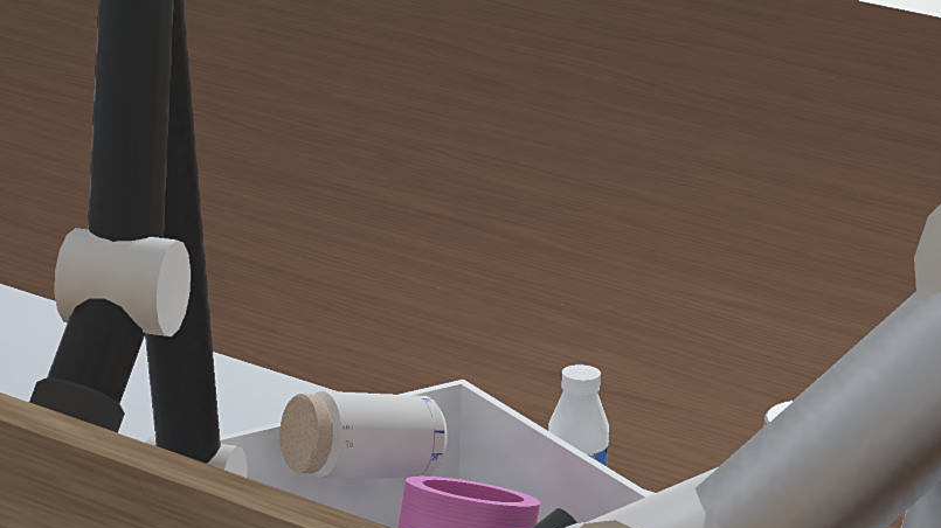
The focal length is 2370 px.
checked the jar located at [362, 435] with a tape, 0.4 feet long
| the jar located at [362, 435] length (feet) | 0.4 |
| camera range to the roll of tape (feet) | 5.4 |
